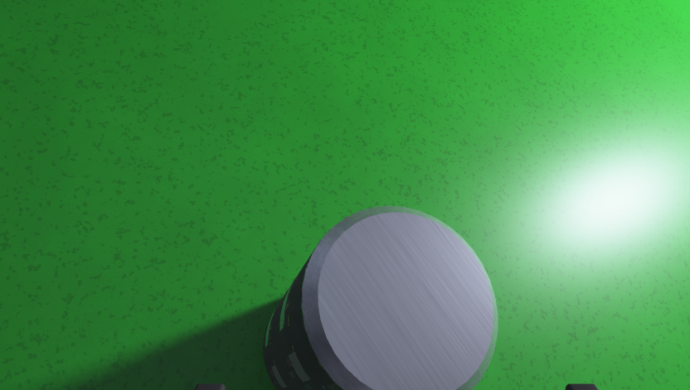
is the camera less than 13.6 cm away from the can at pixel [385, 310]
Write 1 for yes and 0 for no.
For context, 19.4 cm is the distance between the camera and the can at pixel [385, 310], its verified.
0.
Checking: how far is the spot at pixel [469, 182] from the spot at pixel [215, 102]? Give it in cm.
24.7 cm.
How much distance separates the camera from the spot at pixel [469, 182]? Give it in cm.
44.5 cm.
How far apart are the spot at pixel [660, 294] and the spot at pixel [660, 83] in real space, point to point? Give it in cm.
29 cm.
